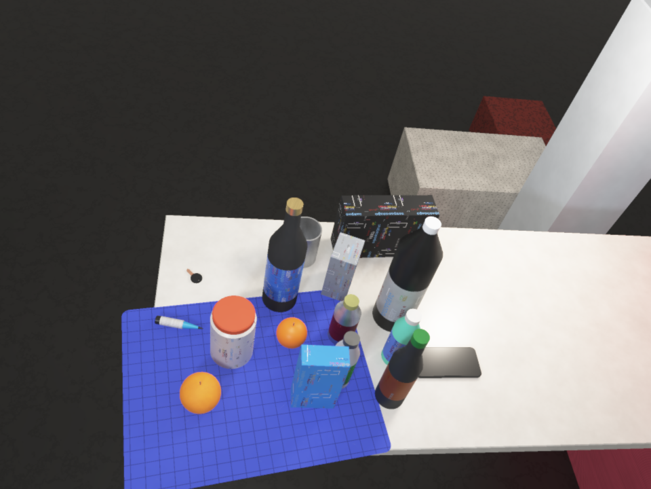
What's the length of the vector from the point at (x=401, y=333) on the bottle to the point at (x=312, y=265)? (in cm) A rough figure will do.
approx 31 cm
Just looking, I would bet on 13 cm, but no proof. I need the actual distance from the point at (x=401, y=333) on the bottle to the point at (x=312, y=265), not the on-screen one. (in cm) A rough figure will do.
Estimated: 31 cm.
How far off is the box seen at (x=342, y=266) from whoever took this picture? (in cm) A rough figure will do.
The depth is 120 cm.
